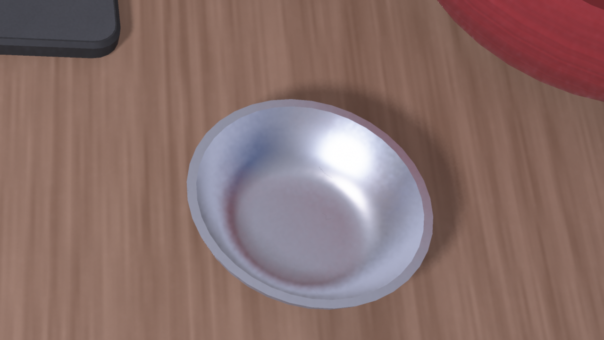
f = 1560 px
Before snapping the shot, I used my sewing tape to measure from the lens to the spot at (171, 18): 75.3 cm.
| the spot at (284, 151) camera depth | 70.7 cm |
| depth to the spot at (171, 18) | 75.3 cm |
